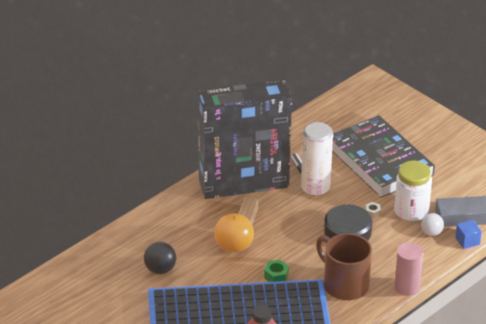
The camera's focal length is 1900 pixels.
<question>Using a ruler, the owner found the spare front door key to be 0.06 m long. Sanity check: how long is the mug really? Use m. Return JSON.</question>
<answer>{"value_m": 0.11}</answer>
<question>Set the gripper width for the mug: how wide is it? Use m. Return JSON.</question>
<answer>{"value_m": 0.08}</answer>
